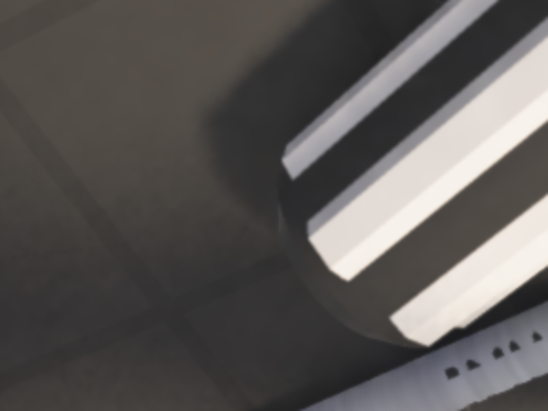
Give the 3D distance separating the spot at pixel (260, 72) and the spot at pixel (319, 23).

8 mm

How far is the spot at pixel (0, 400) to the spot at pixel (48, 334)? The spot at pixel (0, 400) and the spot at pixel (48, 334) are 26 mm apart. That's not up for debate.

26 mm

